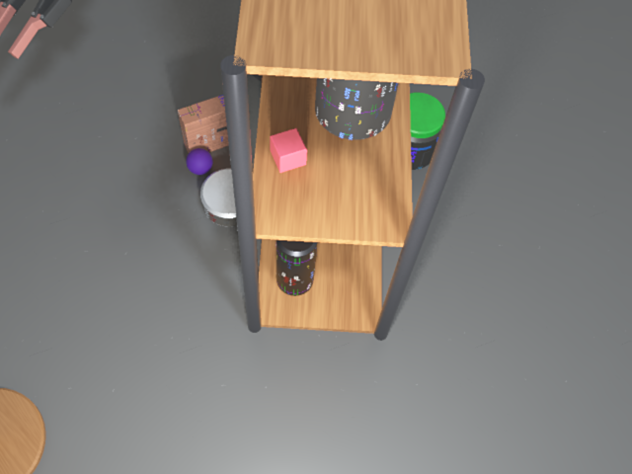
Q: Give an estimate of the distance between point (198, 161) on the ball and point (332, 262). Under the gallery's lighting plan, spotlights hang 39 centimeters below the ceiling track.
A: Around 25 centimeters.
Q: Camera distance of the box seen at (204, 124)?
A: Around 108 centimeters.
